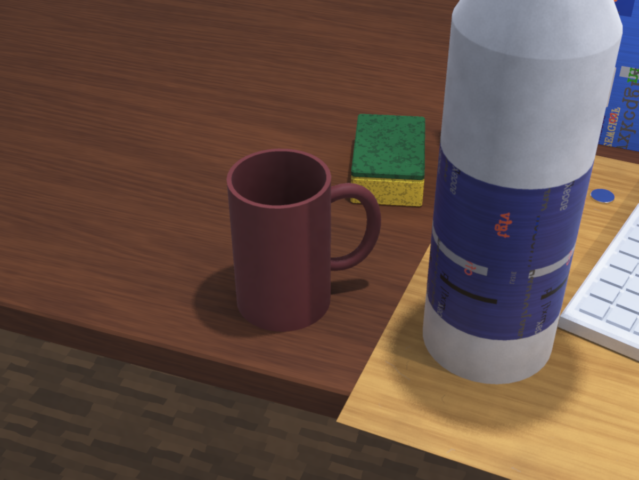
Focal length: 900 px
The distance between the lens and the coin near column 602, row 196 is 74 cm.
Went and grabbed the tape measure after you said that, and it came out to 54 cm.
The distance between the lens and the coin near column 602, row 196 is 54 cm.
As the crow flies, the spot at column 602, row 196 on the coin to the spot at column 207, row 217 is 24 cm.
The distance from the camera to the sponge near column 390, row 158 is 53 cm.
